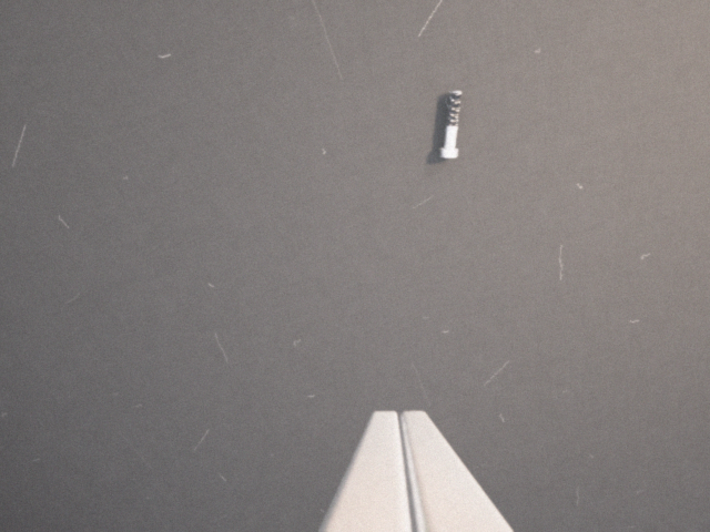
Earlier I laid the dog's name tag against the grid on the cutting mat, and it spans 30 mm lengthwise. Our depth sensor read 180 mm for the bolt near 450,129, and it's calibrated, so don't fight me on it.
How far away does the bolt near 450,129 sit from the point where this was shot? 180 mm
